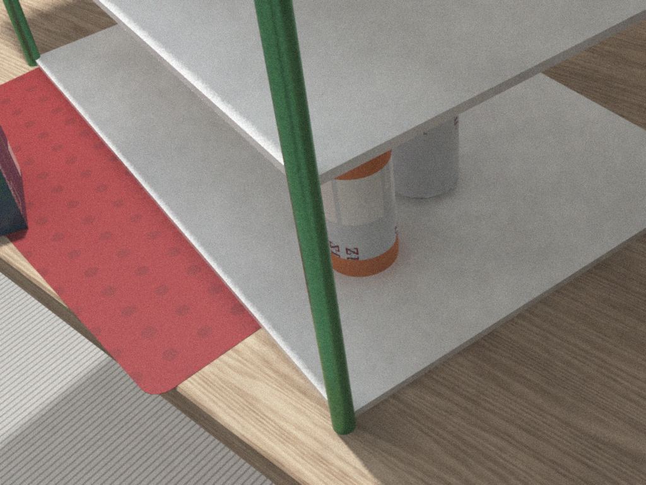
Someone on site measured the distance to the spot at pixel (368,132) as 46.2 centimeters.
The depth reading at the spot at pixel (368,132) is 46.2 centimeters.
